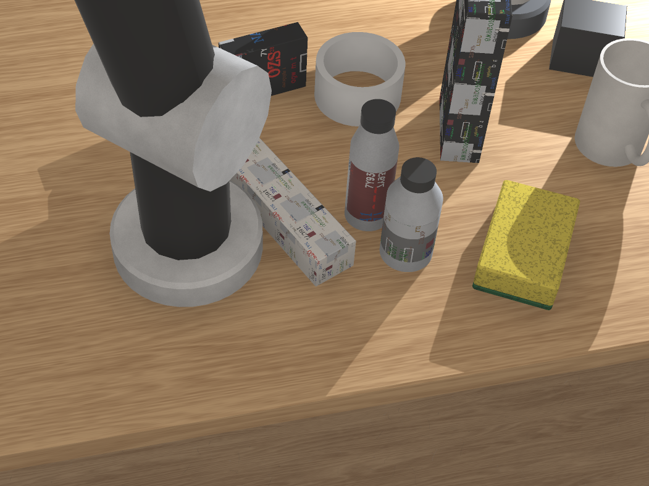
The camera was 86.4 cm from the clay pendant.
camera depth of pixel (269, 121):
111.2 cm
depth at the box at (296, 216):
98.3 cm
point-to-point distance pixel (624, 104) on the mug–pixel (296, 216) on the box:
32.9 cm
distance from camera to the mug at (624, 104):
102.5 cm
